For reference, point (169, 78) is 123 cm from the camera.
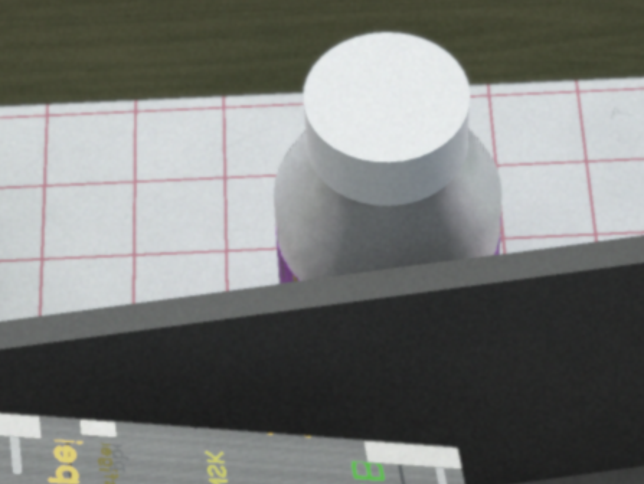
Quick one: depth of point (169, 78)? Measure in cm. 123 cm
